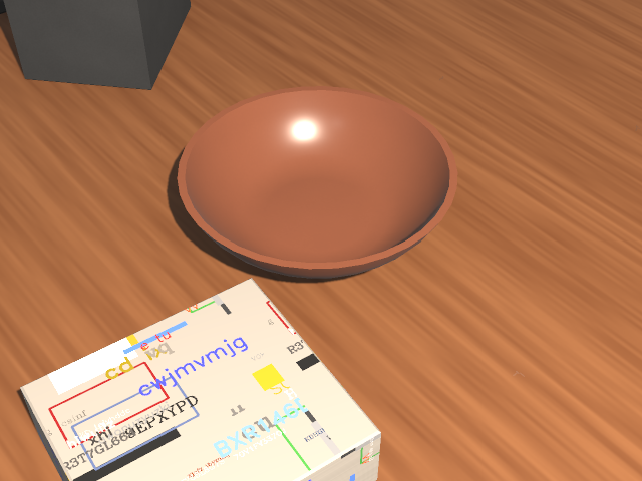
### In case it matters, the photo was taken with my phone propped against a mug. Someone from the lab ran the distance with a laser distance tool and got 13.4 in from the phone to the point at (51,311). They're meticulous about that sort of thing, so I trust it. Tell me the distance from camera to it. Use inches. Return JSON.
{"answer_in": 13.4}

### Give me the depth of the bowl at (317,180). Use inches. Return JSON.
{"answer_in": 15.3}

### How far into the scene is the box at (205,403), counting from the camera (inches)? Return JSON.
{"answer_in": 10.9}

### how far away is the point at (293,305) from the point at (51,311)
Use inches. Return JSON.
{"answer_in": 3.6}

